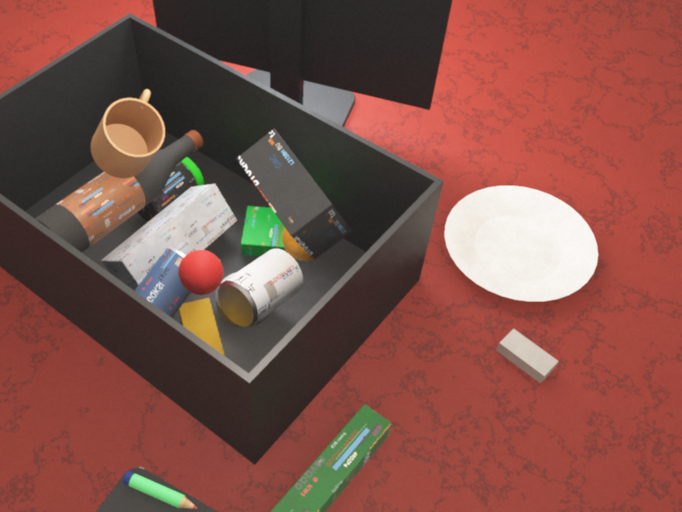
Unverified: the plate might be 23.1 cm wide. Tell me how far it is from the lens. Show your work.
Physical size: about 24.0 cm
Edges: (448, 219), (594, 268)
Size in pixels = sqrt((594 - 448)^2 + (268 - 219)^2) = 154 px
Focal length: about 760 px
Distance = focal length * physical size / size in pixels = 760 * 24.0 / 154 = 118.4 cm
